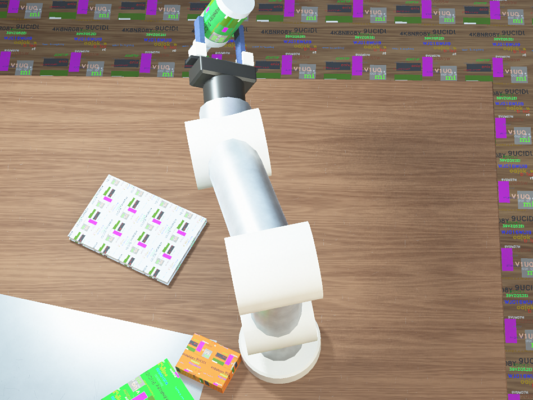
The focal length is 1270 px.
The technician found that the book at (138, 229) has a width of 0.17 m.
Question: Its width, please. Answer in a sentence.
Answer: The answer is 0.17 m.

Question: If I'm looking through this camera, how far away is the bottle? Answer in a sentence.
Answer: The camera is 2.41 m from the bottle.

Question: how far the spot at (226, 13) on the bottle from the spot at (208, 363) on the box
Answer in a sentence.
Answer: I get 0.71 m.

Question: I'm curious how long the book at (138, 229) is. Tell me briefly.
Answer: 0.25 m.

